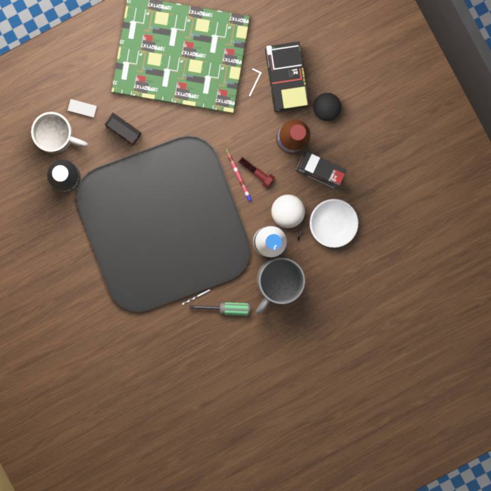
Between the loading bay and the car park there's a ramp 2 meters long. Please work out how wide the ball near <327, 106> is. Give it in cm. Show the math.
Distance from the camera ~ 427.1 cm
Opposite edges: (313, 106), (341, 106)
Size in the image = 341 - 313 = 28 px
Focal length ~ 2150 px
Real size = distance from the camera * size in the image / focal length = 427.1 * 28 / 2150 = 5.6 cm
